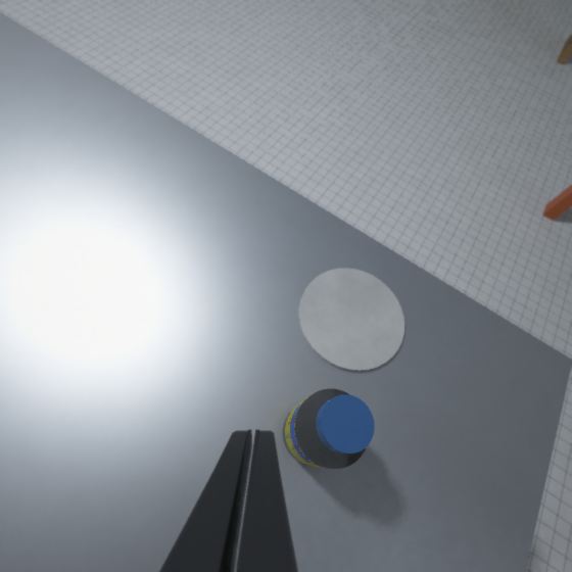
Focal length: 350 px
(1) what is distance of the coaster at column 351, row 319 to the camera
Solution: ~320 mm
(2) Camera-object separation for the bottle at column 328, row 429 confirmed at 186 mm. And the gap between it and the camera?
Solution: 186 mm
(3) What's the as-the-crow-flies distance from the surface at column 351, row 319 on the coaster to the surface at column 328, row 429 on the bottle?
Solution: ~147 mm
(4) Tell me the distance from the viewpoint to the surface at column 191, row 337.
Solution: ~296 mm
